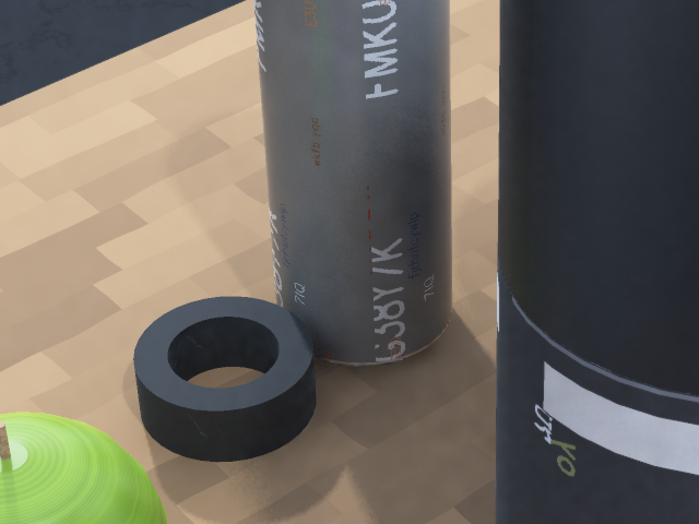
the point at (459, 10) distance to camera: 77.2 centimeters
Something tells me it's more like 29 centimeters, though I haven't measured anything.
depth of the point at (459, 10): 77.2 centimeters
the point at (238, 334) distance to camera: 60.3 centimeters
